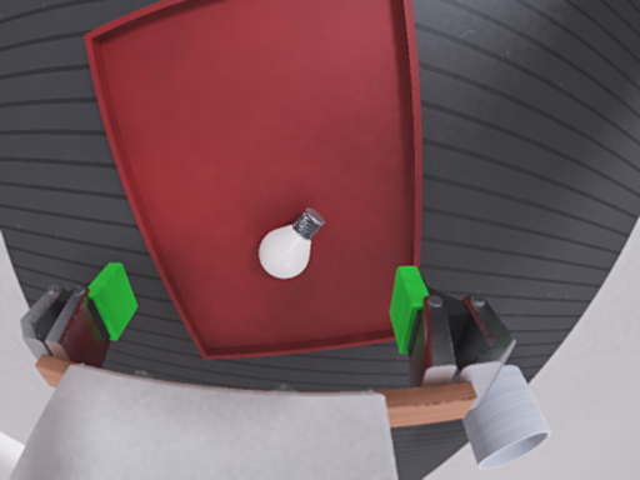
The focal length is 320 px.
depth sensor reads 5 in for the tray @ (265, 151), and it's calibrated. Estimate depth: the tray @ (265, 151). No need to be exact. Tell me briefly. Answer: I'll go with the given 5 in.
